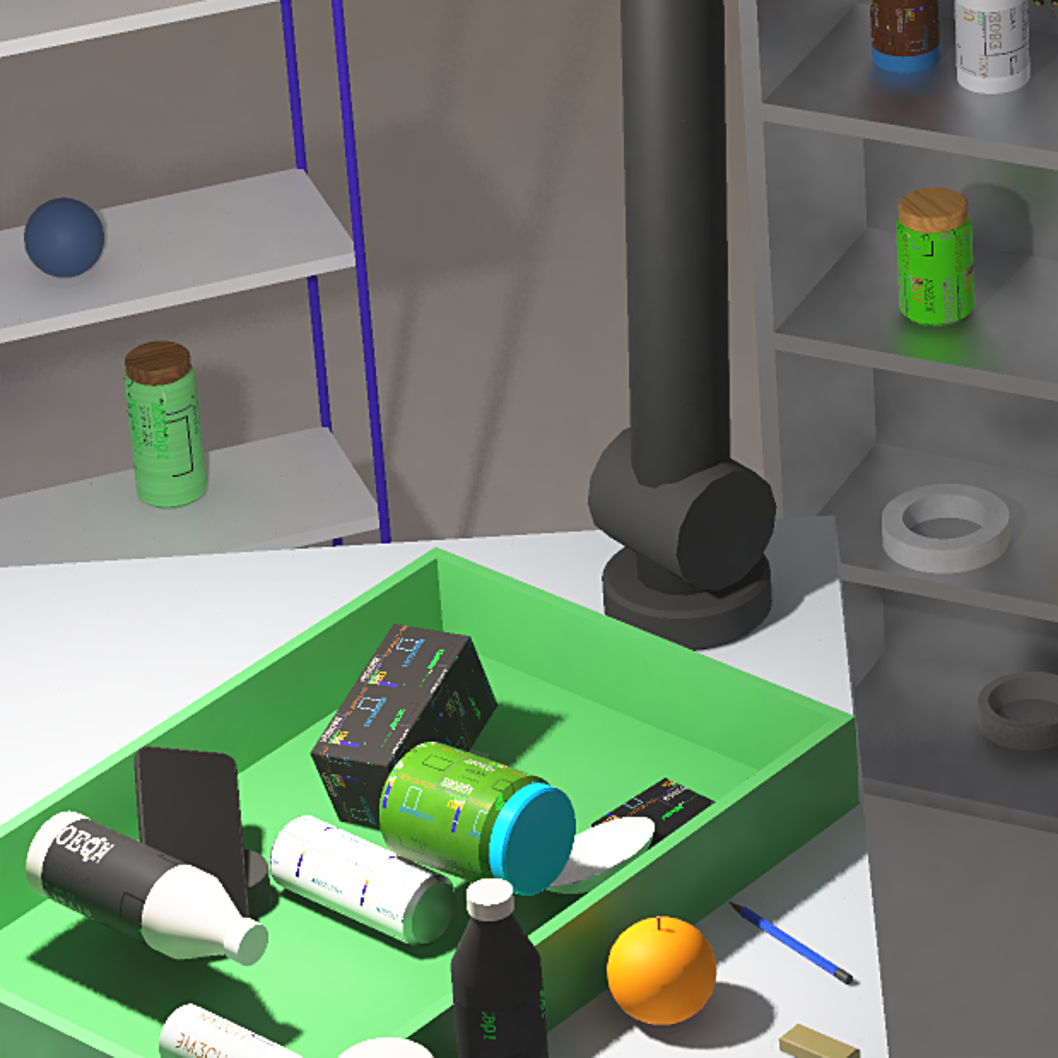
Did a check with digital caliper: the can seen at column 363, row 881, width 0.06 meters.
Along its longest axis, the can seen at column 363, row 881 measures 0.16 meters.
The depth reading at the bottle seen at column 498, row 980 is 4.57 meters.
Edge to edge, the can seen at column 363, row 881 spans 0.06 meters.
